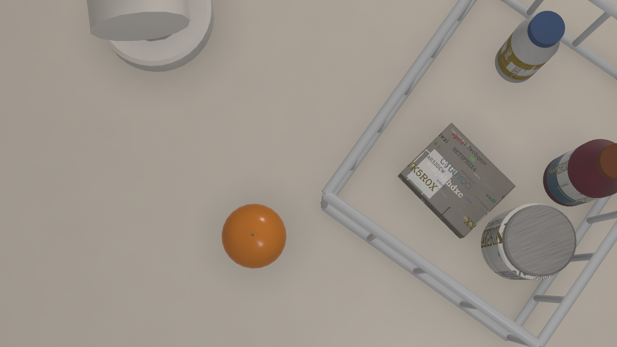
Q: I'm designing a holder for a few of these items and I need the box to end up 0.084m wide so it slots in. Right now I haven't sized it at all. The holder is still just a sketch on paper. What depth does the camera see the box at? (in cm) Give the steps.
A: Actual size ≈ 8.6 cm
Edge pixels: (424, 149), (488, 212)
Size in pixels = √((488 - 424)² + (212 - 149)²) = 90 px
Focal length ≈ 970 px
Distance from the camera = focal length · actual size / size in pixels = 970 · 8.6 / 90 = 92.7 cm
